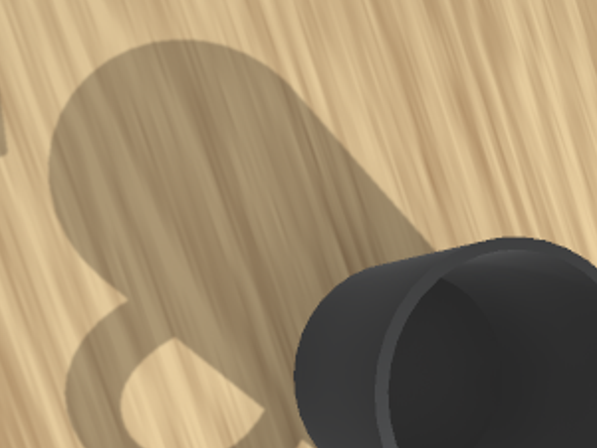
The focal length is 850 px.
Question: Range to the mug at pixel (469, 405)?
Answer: About 25.8 cm.

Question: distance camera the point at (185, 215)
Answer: About 25 cm.

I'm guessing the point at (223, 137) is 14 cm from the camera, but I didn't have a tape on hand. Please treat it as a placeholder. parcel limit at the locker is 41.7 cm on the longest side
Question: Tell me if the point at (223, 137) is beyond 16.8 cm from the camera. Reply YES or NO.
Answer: YES.

